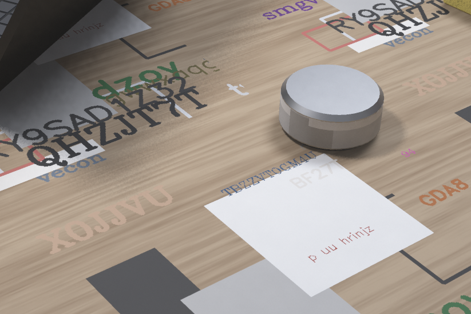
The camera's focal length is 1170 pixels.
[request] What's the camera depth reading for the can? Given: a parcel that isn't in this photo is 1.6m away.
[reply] ~0.938m.
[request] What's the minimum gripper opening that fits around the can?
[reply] ~0.083m.
